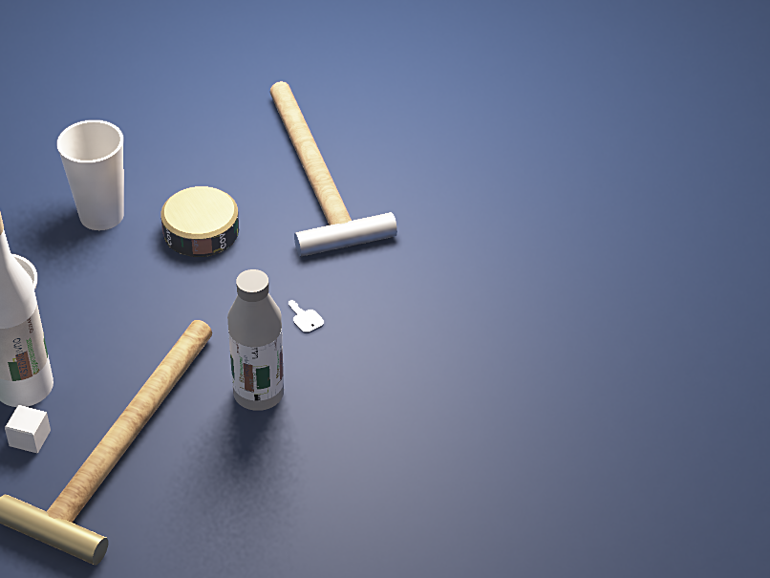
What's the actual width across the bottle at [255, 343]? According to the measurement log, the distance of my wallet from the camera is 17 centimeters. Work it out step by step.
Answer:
Distance from the camera ≈ 139.8 cm
Edges: (229, 341), (281, 339)
Apparent size = √((281 - 229)² + (341 - 339)²) = 52 px
Focal length ≈ 1470 px
True size = distance from the camera · apparent size / focal length = 139.8 · 52 / 1470 = 4.9 cm
